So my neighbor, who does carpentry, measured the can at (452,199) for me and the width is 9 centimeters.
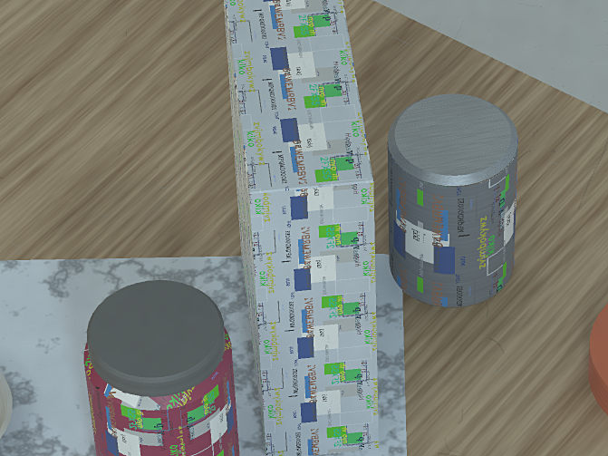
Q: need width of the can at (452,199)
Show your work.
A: Physical size = 9.0 cm (as stated)
No estimate is needed, so the answer is 9.0 cm.
